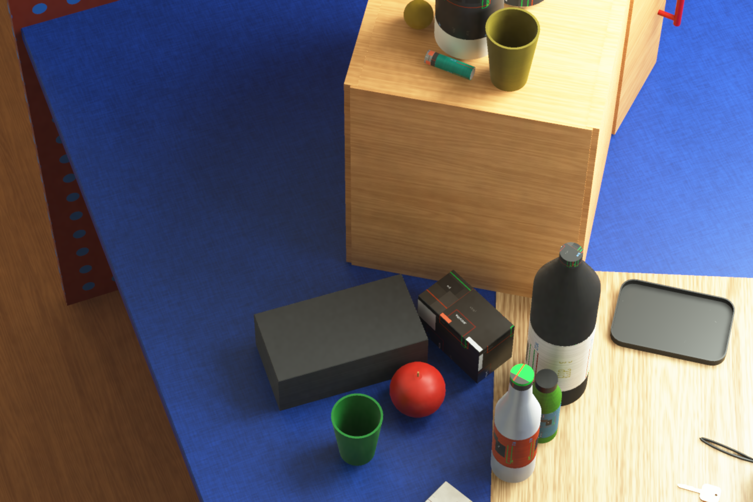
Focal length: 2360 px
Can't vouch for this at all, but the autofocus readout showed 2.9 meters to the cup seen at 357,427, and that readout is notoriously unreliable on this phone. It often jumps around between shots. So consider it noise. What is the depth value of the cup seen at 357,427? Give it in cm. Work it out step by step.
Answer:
Physical size ≈ 6.1 cm
Edges: (333, 429), (380, 429)
Apparent size = 380 - 333 = 47 px
Distance from the camera = focal length × physical size / apparent size = 2360 × 6.1 / 47 = 306.3 cm
